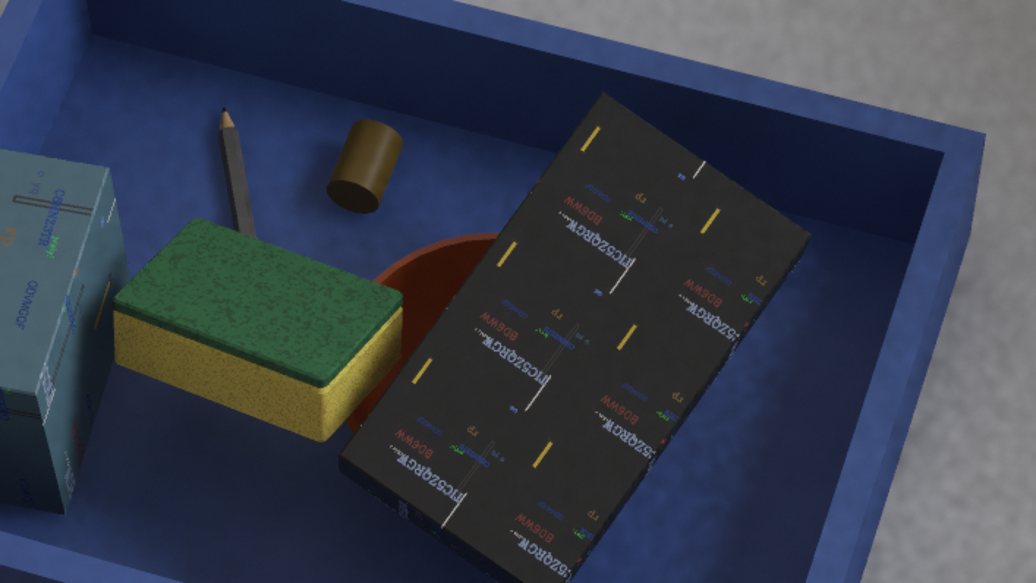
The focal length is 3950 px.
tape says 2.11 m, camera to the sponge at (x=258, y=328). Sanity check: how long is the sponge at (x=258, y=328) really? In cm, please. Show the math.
Distance = 211.0 cm (your figure)
Edge pixels: (131, 278), (383, 376)
Span in the image = √((383 - 131)² + (376 - 278)²) = 270 px
Physical span = distance · span in the image / focal length = 211.0 · 270 / 3950 = 14.4 cm
